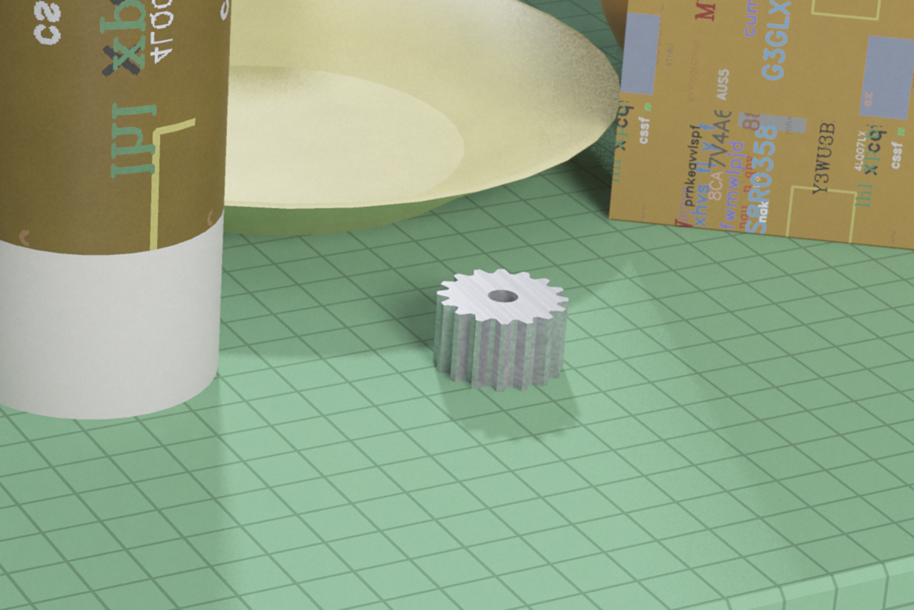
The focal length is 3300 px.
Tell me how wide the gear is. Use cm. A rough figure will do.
3

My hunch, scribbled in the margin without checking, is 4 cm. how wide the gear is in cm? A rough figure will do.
3

